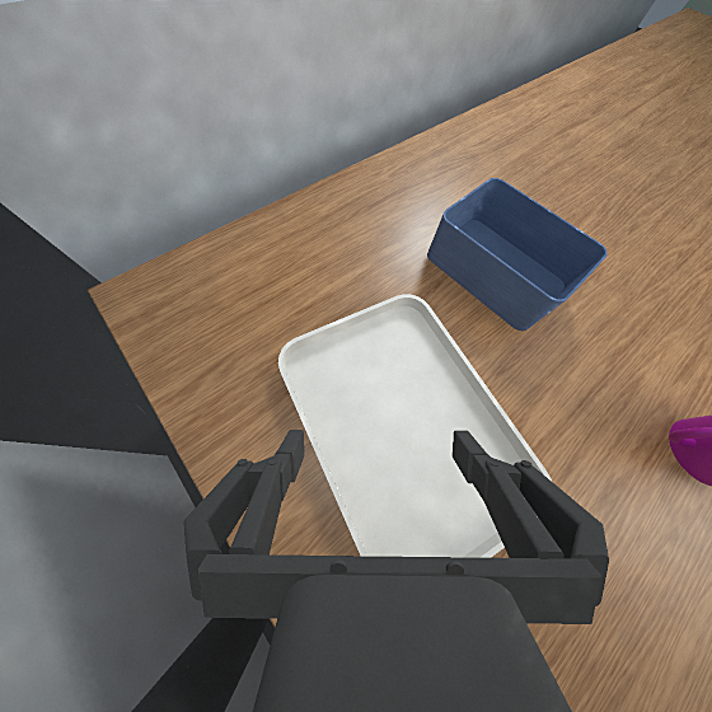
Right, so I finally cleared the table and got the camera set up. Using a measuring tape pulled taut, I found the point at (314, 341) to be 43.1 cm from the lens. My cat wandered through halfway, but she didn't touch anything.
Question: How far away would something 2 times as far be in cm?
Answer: 86.2

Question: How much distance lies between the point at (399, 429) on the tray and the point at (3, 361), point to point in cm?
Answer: 186.7

